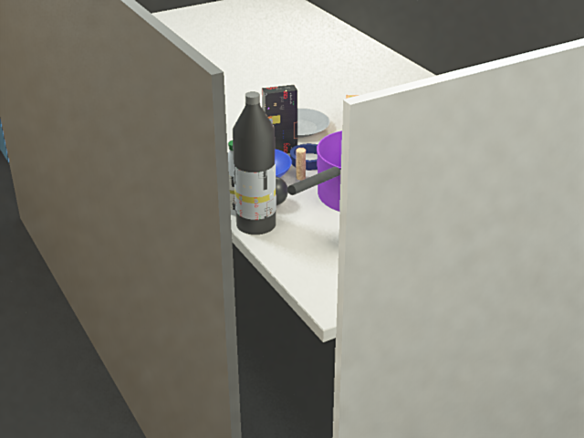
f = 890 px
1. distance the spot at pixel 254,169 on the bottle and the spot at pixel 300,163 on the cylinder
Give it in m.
About 0.28 metres
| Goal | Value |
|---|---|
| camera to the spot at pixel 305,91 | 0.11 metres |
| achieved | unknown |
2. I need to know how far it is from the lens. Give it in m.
About 2.55 metres
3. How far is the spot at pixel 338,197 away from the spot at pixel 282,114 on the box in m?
About 0.31 metres
